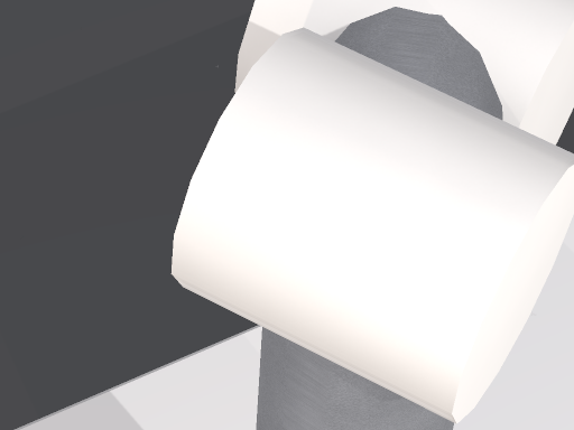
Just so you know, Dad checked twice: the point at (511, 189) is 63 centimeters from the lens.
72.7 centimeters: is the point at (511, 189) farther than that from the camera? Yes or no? no
